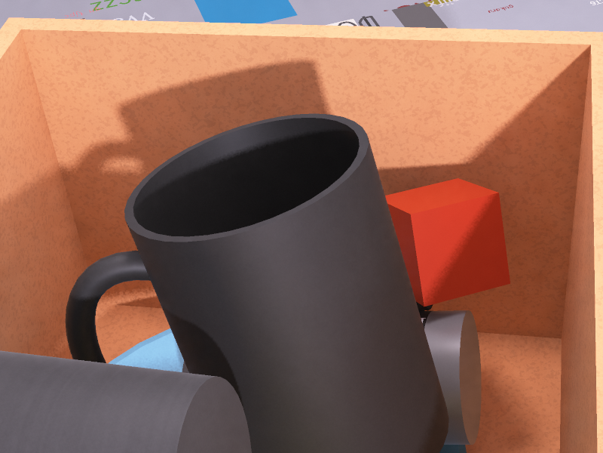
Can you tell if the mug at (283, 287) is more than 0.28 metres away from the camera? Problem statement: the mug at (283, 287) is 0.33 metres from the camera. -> yes
